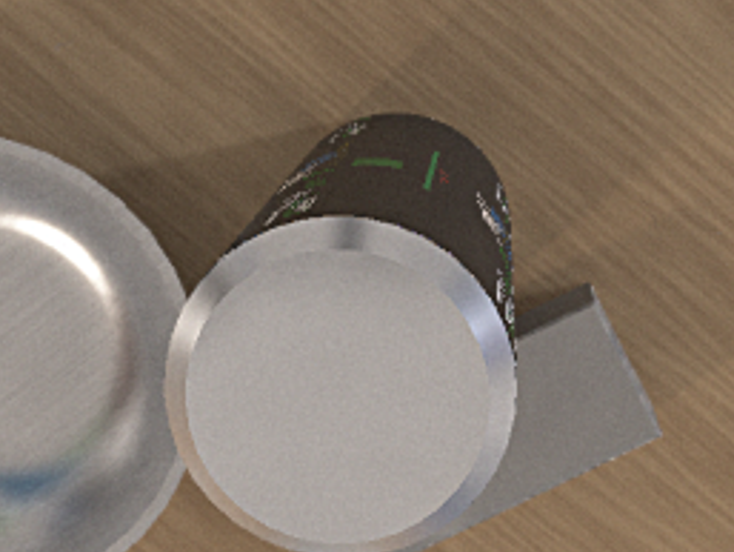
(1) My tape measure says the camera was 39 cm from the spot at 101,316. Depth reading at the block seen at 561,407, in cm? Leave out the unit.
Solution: 36.7
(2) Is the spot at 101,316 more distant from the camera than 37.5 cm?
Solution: Yes
